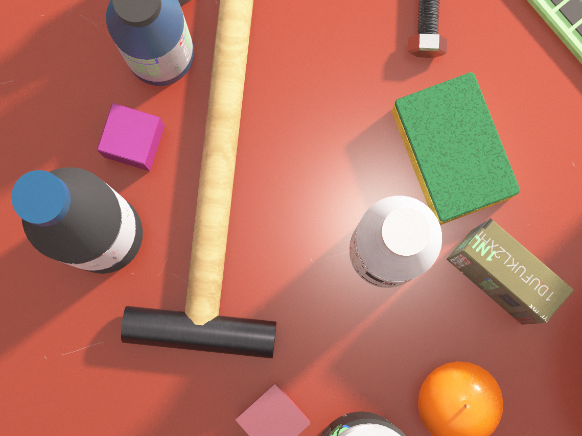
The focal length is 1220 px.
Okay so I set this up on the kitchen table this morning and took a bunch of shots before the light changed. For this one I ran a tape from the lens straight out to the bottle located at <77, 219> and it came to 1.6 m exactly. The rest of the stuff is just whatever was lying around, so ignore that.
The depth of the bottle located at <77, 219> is 1.6 m.
